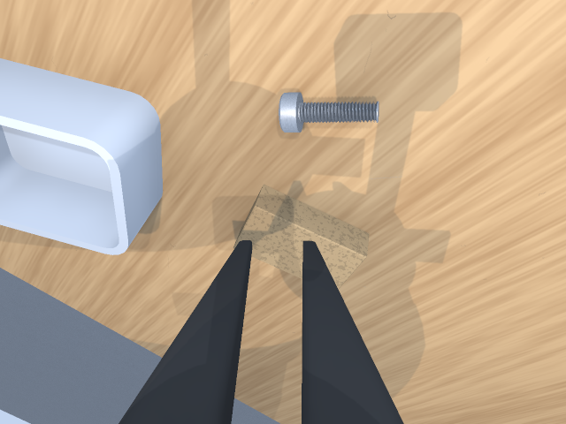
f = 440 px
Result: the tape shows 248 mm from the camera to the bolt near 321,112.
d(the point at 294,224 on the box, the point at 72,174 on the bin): 181 mm
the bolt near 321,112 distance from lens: 248 mm
